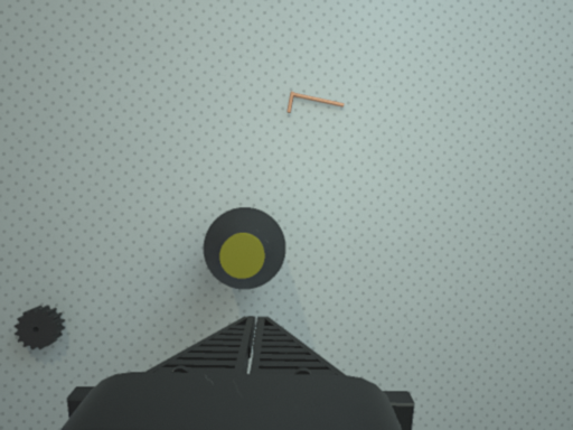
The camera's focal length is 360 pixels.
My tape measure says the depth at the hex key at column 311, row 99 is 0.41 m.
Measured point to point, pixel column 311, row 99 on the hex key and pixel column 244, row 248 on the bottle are 0.24 m apart.
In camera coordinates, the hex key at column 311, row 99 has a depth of 0.41 m.
